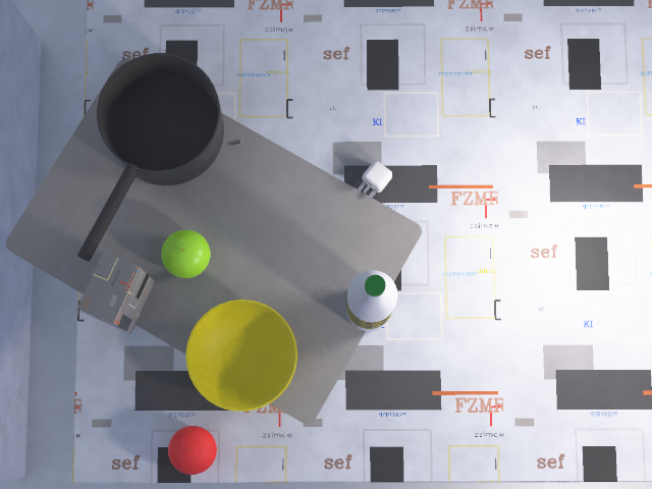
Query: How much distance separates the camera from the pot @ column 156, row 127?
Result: 2.08 metres
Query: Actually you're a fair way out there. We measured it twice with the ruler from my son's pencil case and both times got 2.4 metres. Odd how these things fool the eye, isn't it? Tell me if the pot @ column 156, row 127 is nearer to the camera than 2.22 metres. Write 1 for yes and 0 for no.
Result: 0
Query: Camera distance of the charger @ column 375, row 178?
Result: 2.34 metres
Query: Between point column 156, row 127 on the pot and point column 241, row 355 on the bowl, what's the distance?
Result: 0.48 metres
